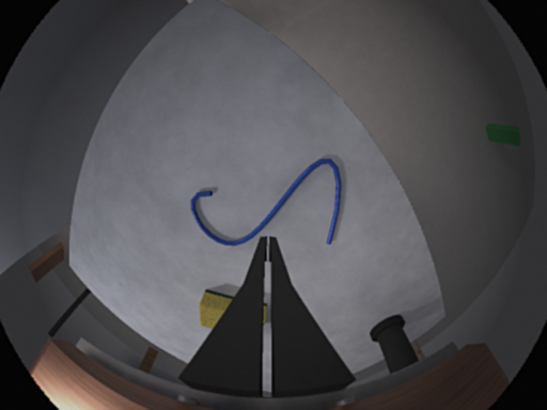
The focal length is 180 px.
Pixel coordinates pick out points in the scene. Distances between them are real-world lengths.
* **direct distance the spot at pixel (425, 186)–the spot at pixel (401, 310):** 120.1 centimeters.
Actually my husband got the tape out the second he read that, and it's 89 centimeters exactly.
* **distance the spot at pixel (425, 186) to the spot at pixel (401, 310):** 89 centimeters.
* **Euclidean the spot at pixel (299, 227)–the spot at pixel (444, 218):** 129.4 centimeters.
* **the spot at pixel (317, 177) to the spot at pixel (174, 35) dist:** 19.9 centimeters.
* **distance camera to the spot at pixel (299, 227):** 16.8 centimeters.
